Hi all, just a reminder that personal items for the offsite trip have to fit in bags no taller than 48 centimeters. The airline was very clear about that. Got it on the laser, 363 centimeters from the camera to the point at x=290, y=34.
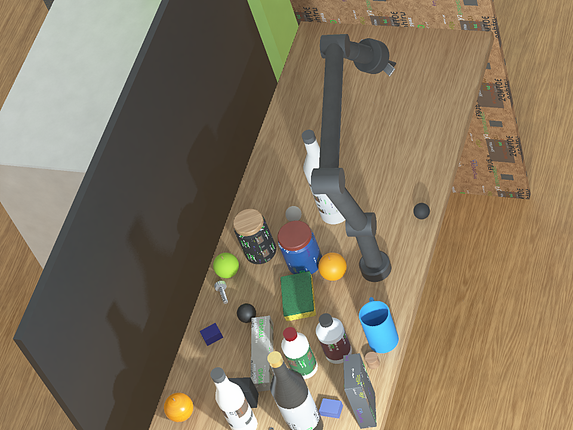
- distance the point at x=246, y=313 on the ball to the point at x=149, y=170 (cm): 34
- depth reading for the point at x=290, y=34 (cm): 363
